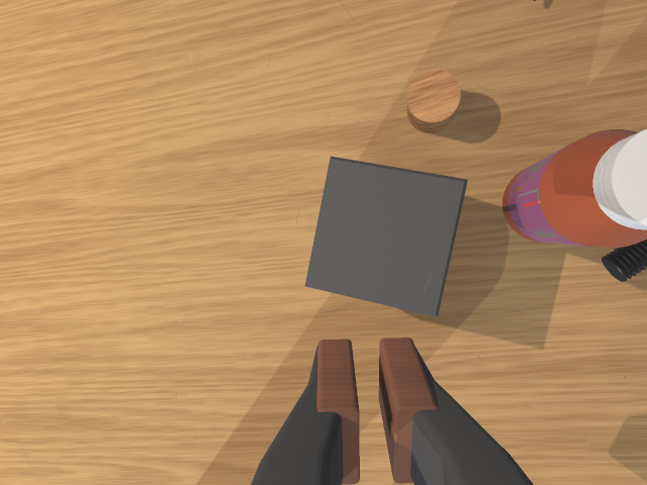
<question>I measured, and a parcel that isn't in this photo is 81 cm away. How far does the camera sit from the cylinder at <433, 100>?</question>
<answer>about 21.7 cm</answer>
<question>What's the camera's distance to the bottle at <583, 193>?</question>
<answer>about 14 cm</answer>
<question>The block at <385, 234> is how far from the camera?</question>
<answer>about 18.8 cm</answer>
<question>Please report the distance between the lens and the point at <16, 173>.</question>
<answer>about 30.1 cm</answer>
